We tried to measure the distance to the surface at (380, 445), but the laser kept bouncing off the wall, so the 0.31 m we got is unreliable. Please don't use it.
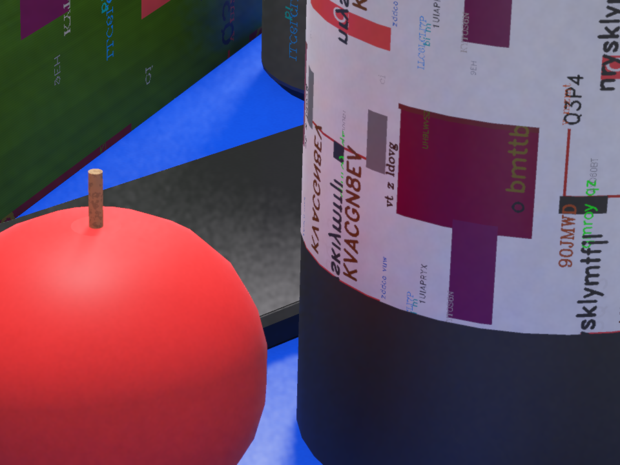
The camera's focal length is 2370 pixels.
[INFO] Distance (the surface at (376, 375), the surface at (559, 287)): 0.04 m
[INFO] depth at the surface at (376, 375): 0.426 m
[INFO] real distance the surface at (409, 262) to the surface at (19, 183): 0.159 m
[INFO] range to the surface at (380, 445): 0.431 m
